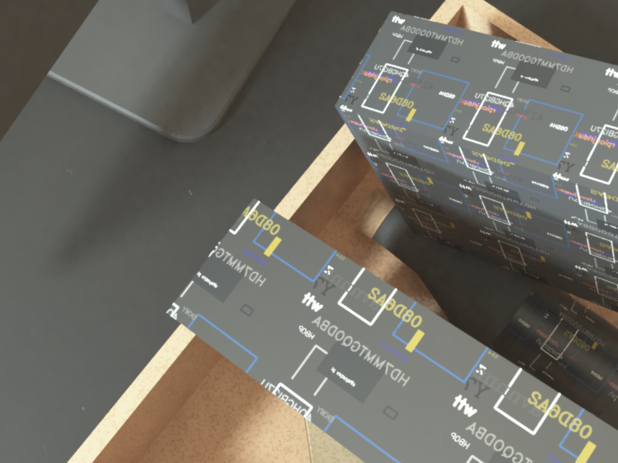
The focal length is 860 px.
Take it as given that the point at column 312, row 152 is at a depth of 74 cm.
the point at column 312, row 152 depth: 74 cm
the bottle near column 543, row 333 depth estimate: 62 cm
